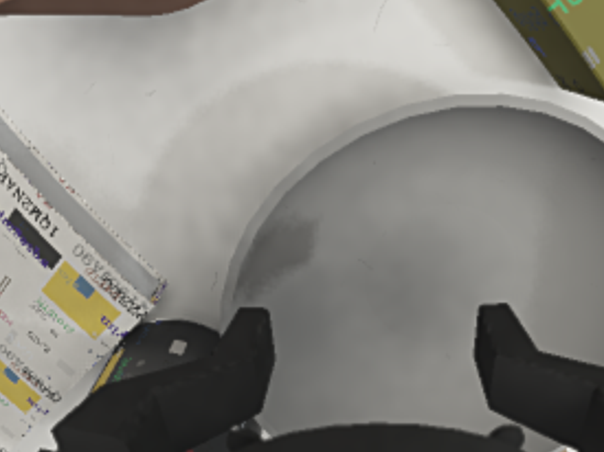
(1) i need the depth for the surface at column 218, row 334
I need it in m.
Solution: approx. 0.187 m
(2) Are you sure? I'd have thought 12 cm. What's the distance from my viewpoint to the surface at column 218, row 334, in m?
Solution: approx. 0.187 m
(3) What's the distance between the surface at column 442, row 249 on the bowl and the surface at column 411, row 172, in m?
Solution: approx. 0.032 m
